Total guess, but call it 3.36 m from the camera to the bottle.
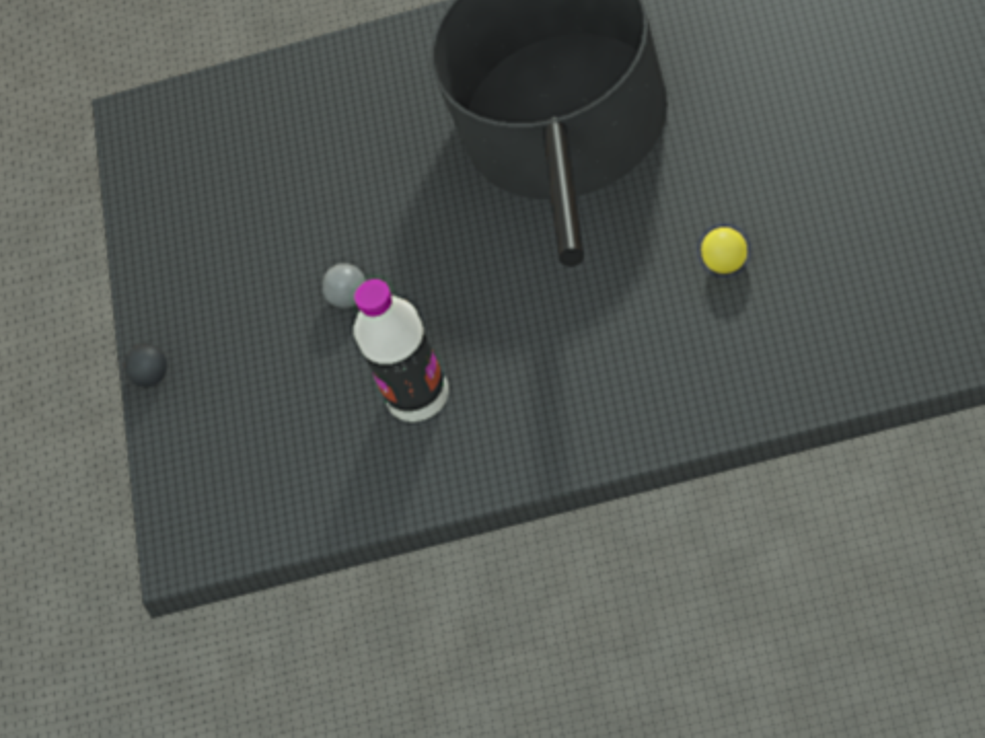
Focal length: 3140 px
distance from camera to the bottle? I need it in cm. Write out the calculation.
Real span ~ 5.5 cm
Endpoints: (369, 362), (427, 335)
Span in pixels = sqrt((427 - 369)**2 + (362 - 335)**2) = 64 px
Depth = focal length * real span / span in pixels = 3140 * 5.5 / 64 = 269.8 cm
